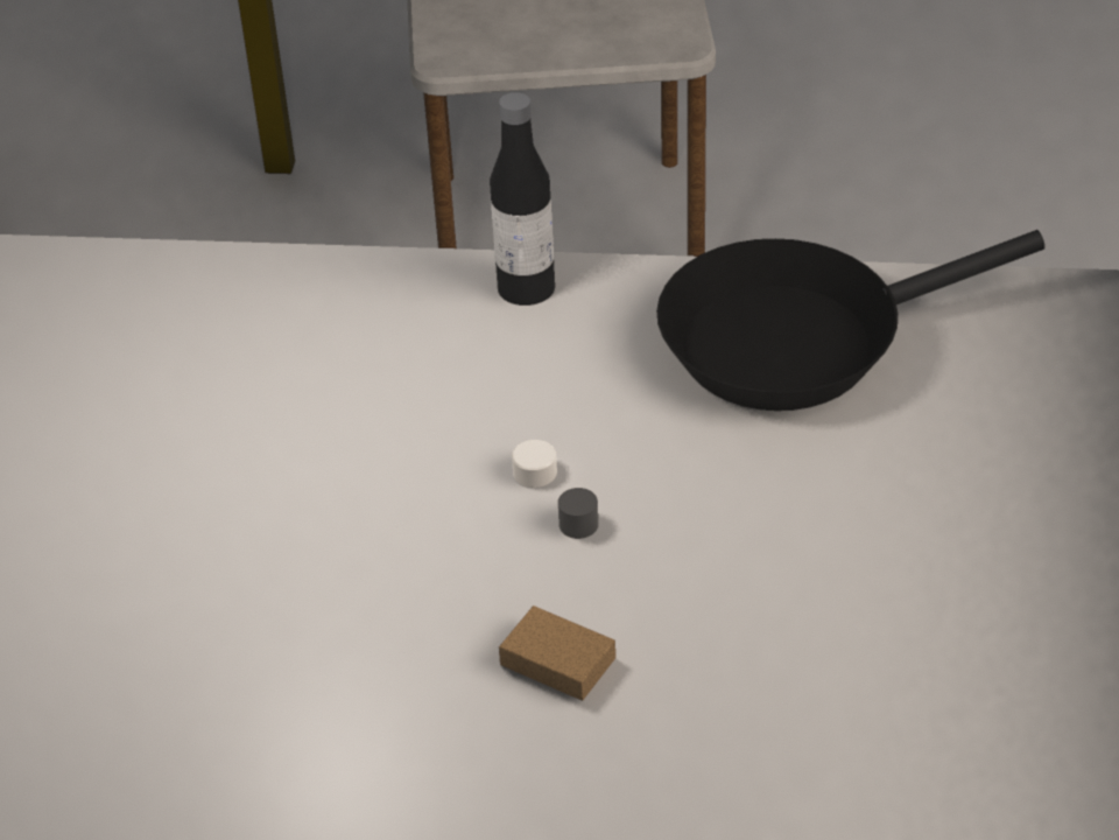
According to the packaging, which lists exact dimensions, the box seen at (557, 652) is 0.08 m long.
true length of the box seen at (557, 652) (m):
0.08
